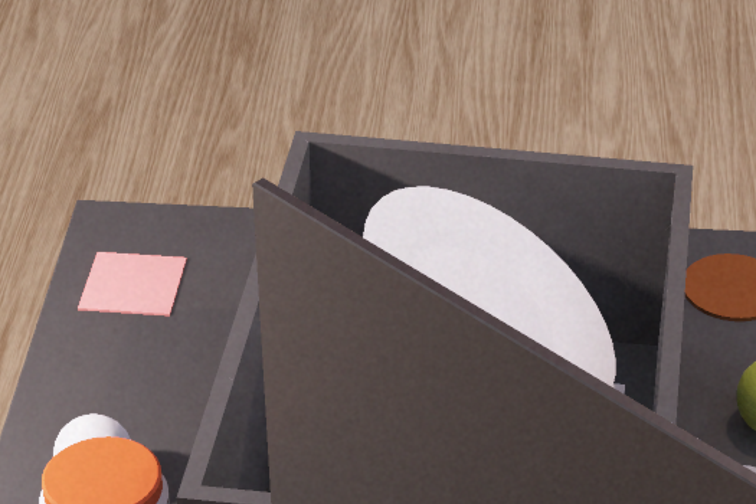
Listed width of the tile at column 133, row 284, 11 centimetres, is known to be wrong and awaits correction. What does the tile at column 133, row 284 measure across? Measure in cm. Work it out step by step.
Depth: about 169.4 cm
Edges: (87, 280), (177, 286)
Size in the image = sqrt((177 - 87)^2 + (286 - 280)^2) = 90 px
Focal length: about 2080 px
Physical size = depth * size in the image / focal length = 169.4 * 90 / 2080 = 7.3 cm
